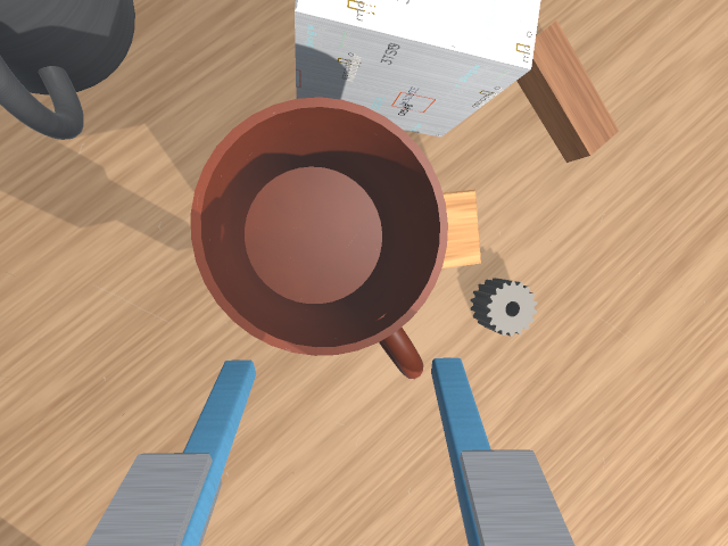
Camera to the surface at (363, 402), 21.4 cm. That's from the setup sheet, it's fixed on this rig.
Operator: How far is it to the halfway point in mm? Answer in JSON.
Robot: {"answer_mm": 107}
